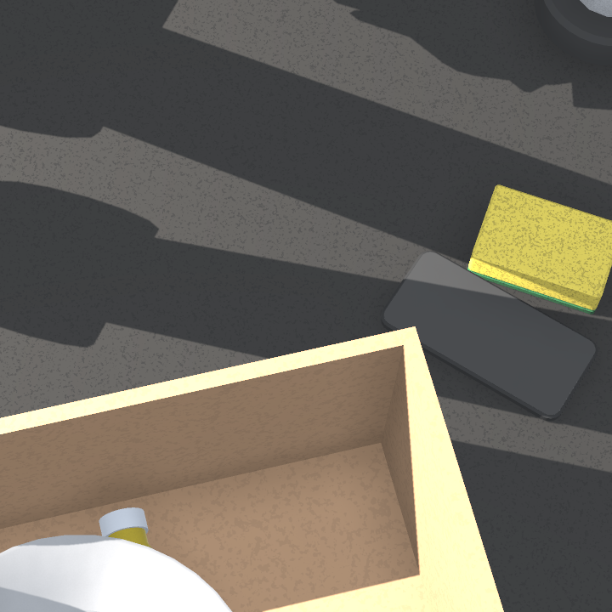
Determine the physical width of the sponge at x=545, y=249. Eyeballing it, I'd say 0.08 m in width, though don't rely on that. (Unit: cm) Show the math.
Distance: about 135.3 cm
Opposite edges: (481, 228), (609, 270)
Size in pixels = sqrt((609 - 481)^2 + (270 - 228)^2) = 135 px
Focal length: about 1950 px
True size = distance * size in pixels / focal length = 135.3 * 135 / 1950 = 9.4 cm
